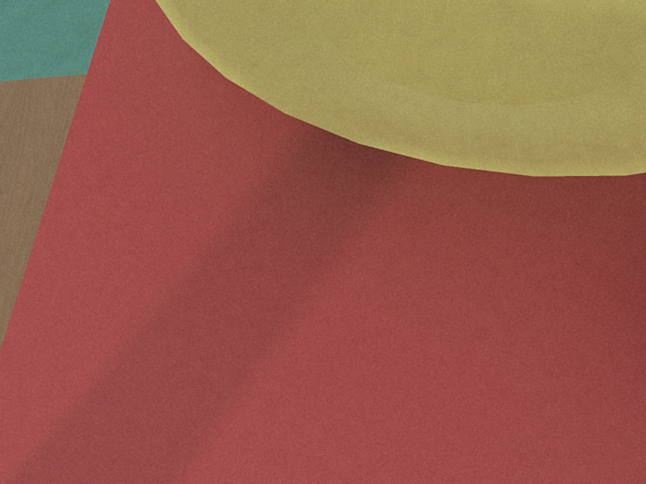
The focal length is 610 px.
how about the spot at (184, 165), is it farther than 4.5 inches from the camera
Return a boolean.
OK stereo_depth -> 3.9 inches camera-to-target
False
